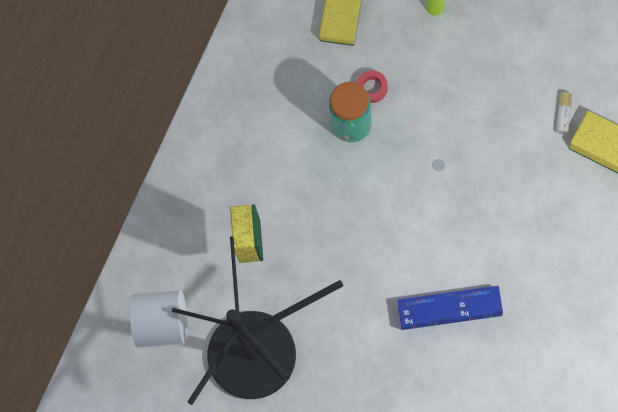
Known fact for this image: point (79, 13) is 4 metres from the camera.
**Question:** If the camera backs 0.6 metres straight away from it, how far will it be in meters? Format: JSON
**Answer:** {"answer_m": 4.6}

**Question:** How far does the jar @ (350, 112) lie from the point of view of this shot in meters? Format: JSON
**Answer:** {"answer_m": 3}

